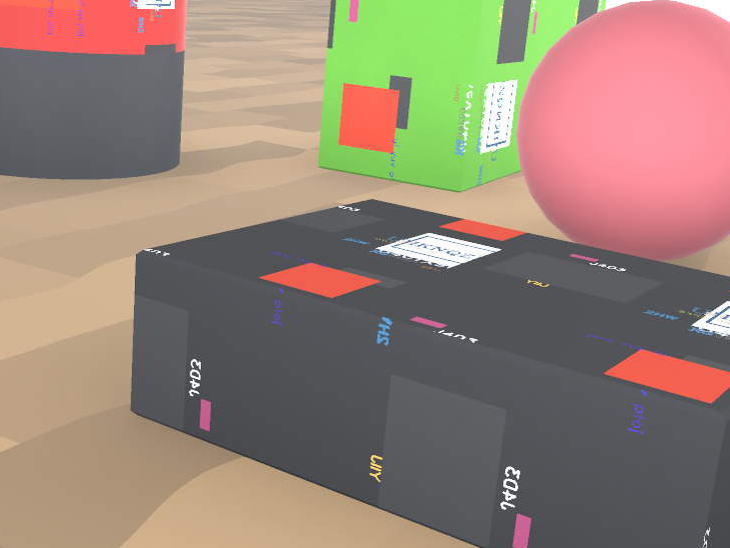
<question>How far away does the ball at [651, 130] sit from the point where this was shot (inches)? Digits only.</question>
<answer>11</answer>
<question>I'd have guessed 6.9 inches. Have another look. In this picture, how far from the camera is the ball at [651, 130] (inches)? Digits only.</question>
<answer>11</answer>
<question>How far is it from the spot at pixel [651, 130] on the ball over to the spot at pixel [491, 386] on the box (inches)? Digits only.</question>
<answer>6</answer>
